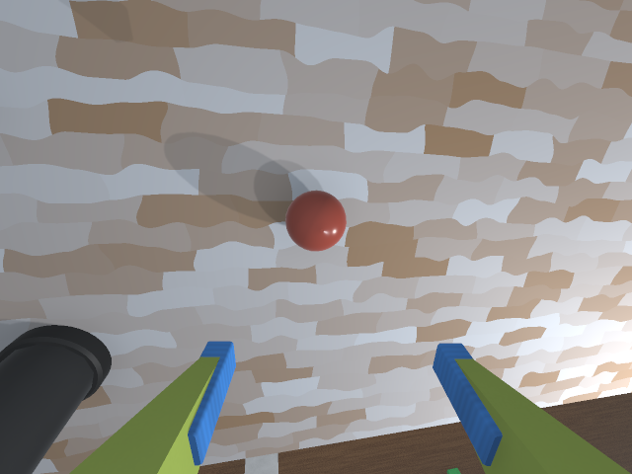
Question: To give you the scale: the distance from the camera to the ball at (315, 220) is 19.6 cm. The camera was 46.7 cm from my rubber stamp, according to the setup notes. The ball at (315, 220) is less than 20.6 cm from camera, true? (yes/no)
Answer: yes

